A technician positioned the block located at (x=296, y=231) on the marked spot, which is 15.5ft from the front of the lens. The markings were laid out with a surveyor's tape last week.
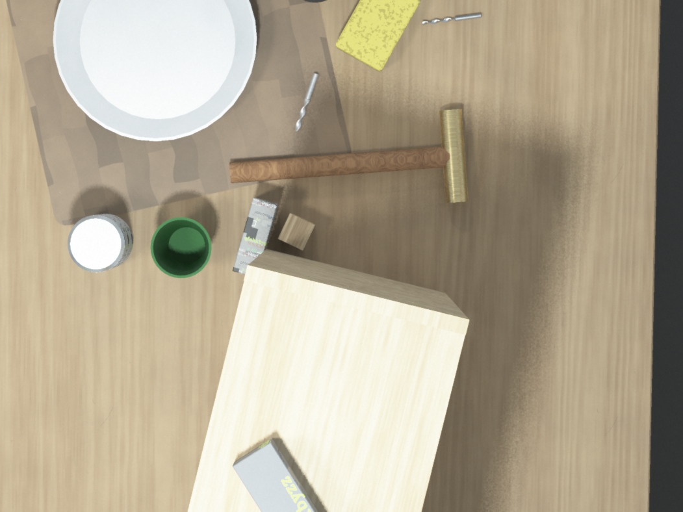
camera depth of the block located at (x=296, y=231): 15.5ft
